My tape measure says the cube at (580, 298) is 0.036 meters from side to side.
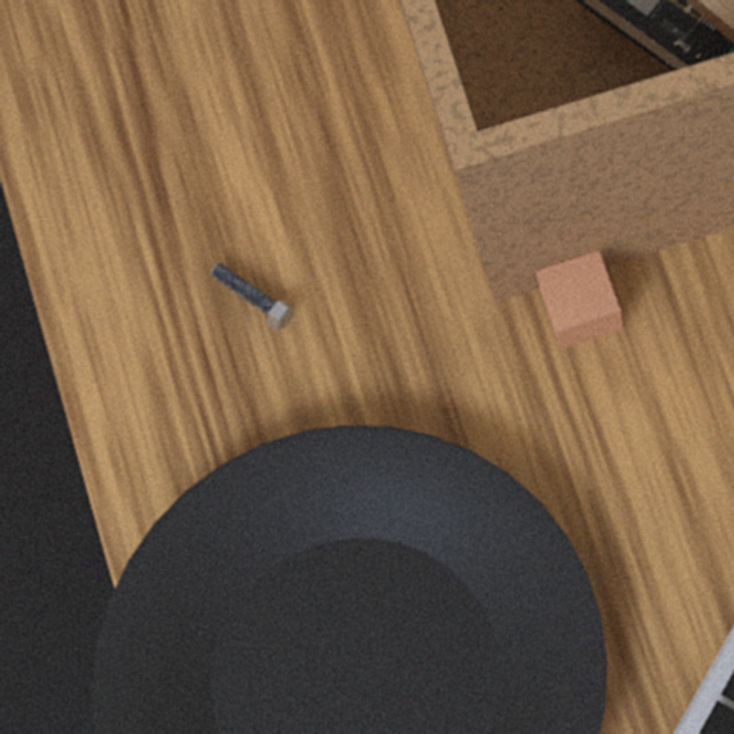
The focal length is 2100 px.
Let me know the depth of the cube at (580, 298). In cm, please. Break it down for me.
Real size = 3.6 cm, as given
Edges: (548, 310), (612, 288)
Size in pixels = √((612 − 548)² + (310 − 288)²) = 68 px
Depth = focal length × real size / size in pixels = 2100 × 3.6 / 68 = 111.2 cm
